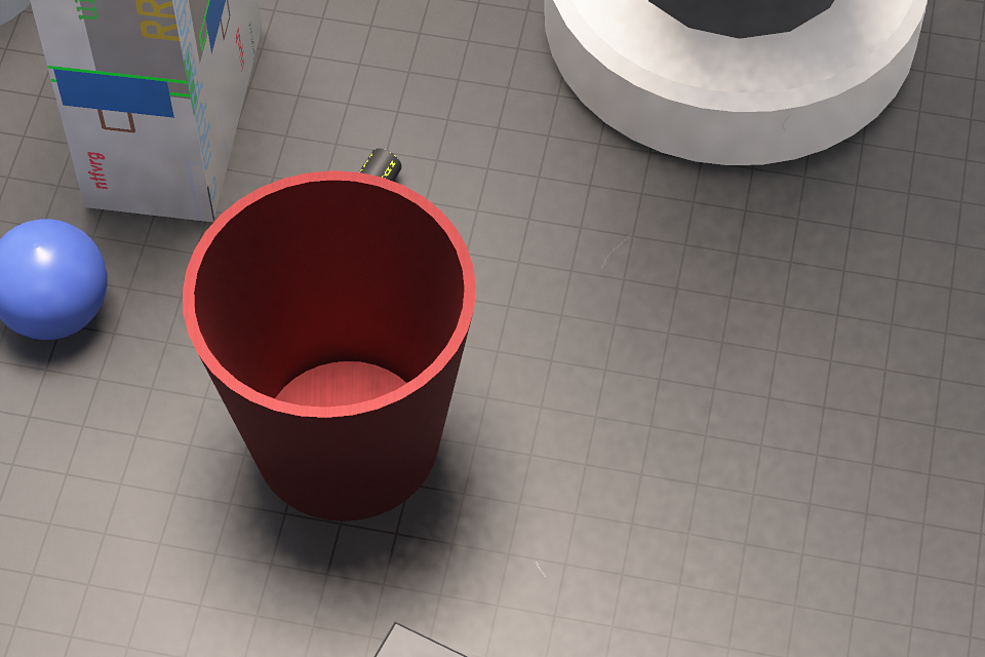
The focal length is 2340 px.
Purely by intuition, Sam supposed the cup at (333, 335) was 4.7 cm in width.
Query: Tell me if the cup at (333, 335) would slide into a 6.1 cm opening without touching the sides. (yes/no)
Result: No.
